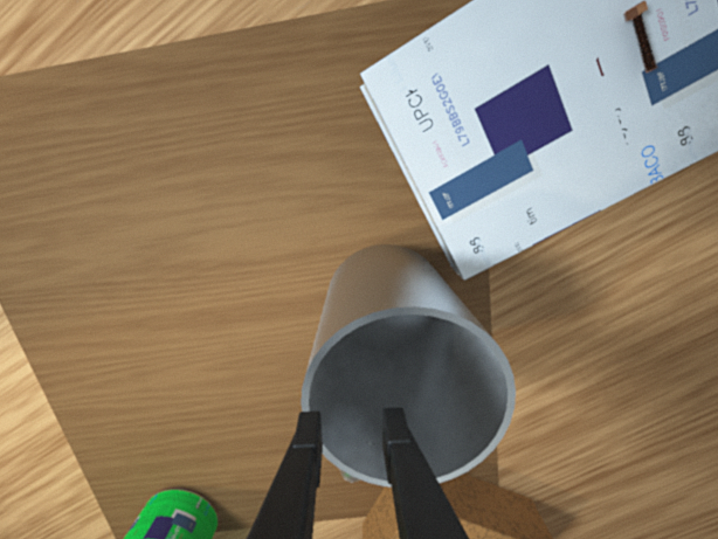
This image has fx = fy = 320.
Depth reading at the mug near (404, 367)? About 8.4 inches from the camera.
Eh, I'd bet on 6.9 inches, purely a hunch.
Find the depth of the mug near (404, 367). I'd say 8.4 inches.
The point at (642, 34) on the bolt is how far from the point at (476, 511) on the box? About 12.5 inches.
